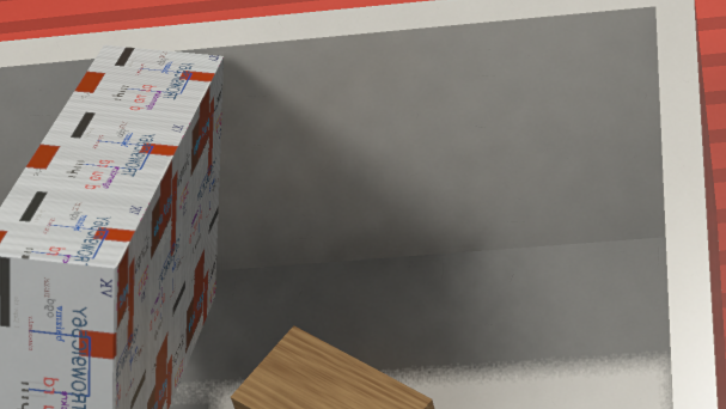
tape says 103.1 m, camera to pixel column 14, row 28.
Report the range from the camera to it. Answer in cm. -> I think there's been a mix-up: it looks like 103.1 cm, not 103.1 m.
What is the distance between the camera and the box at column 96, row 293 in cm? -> 68.5 cm.
